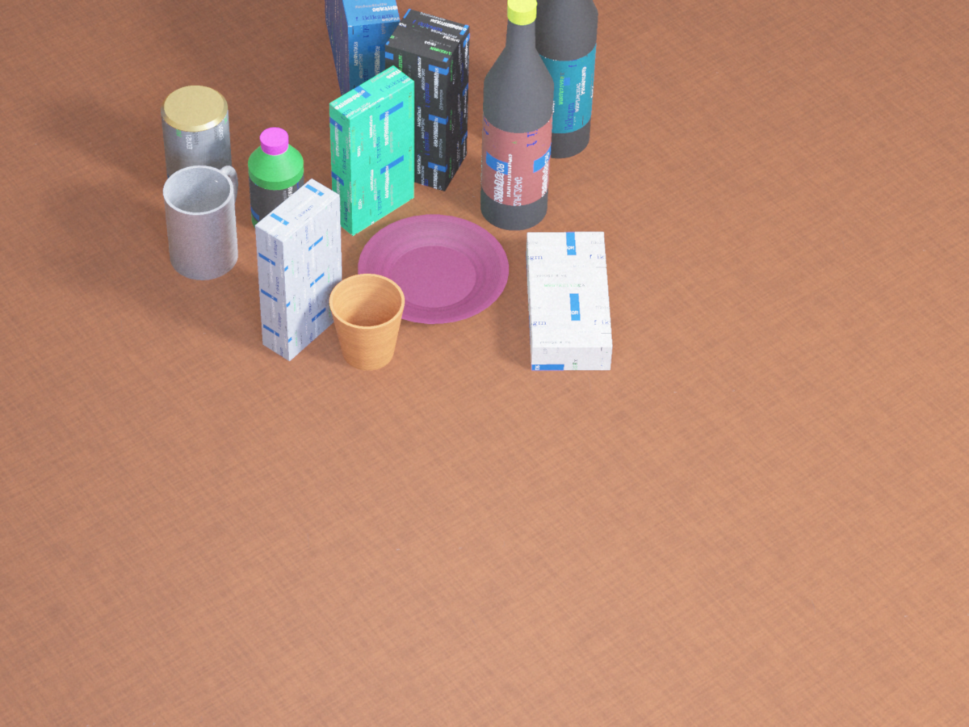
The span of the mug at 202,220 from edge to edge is 0.07 m.
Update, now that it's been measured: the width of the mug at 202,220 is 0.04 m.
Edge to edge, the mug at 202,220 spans 0.04 m.
